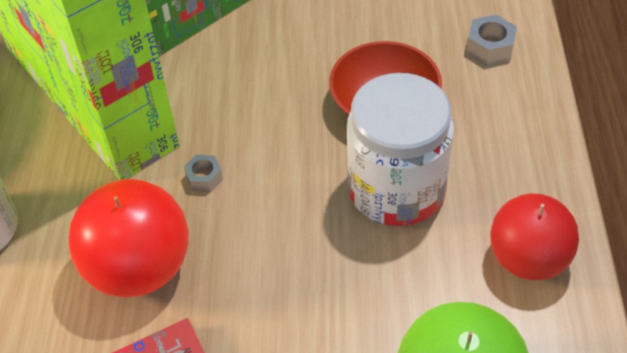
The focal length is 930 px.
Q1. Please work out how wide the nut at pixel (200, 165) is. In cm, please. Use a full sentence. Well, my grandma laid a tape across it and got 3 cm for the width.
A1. For the nut at pixel (200, 165), the width is 3 cm.

